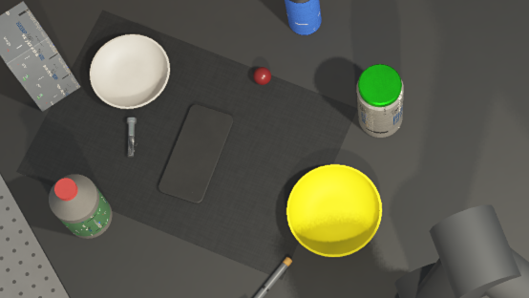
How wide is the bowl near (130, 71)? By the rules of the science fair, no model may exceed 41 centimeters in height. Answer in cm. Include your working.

Distance from the camera ~ 202.1 cm
Edge pixels: (90, 71), (169, 71)
Size in pixels = 169 - 90 = 79 px
Focal length ~ 1280 px
Real size = distance from the camera * size in pixels / focal length = 202.1 * 79 / 1280 = 12.5 cm
